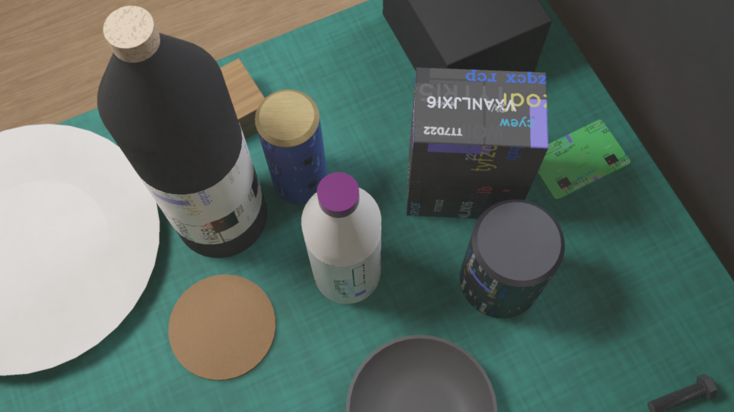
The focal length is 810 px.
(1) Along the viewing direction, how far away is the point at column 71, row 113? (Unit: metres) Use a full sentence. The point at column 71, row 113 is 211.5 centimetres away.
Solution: The camera is separated from the point at column 71, row 113 by 2.115m.
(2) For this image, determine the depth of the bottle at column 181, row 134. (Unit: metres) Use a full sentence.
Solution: The camera sees the bottle at column 181, row 134 at a depth of 0.611m.
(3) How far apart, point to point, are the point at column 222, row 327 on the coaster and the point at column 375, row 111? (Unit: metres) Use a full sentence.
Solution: From the point at column 222, row 327 on the coaster to the point at column 375, row 111 it is 0.298m.
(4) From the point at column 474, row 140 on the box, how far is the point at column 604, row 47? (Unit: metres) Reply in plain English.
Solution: Straight-line distance, the point at column 474, row 140 on the box to the point at column 604, row 47: 0.454m.
